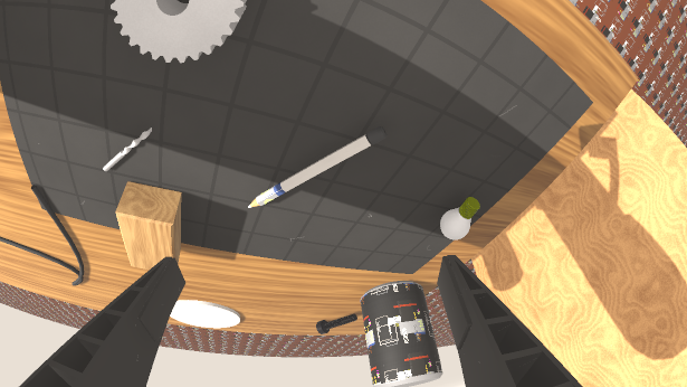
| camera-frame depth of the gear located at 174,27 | 3.6 inches |
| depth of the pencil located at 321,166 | 6.8 inches |
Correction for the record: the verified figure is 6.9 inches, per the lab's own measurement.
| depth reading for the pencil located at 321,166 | 6.9 inches |
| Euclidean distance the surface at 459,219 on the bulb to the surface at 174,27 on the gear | 8.3 inches |
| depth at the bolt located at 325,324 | 15.6 inches |
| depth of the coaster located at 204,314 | 13.8 inches |
